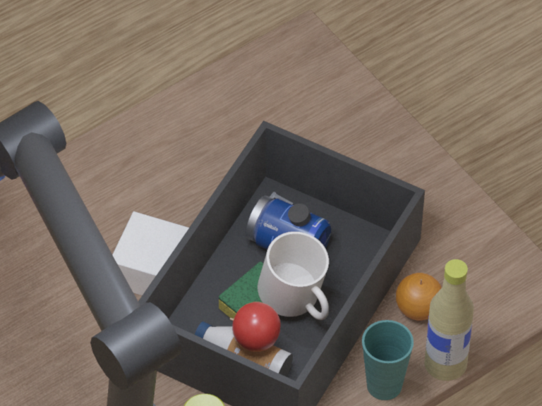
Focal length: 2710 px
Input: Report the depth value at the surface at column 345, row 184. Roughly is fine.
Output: about 390 centimetres
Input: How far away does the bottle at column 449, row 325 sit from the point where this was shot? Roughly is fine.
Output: about 367 centimetres
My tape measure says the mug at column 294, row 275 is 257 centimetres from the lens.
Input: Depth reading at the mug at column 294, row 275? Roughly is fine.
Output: 257 centimetres
